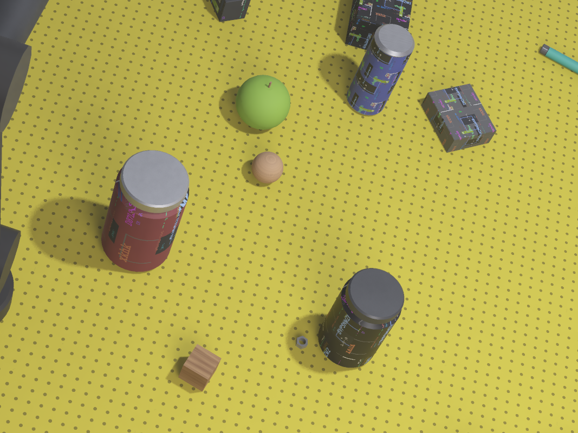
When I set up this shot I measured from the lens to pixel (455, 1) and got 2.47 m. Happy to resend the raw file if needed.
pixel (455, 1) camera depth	2.47 m.
